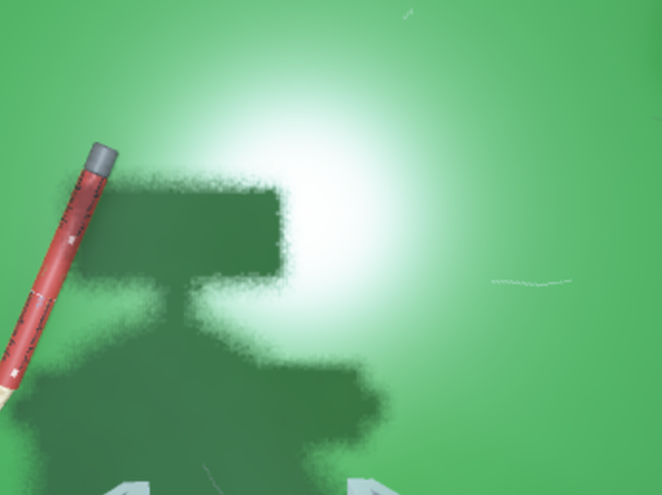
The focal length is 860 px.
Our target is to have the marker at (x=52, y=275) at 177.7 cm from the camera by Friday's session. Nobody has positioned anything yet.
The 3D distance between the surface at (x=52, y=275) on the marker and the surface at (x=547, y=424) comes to 22.5 cm.
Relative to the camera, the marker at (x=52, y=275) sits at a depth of 35.7 cm.
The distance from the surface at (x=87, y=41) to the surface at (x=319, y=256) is 13.9 cm.
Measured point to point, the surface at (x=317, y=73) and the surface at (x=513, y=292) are 12.8 cm apart.
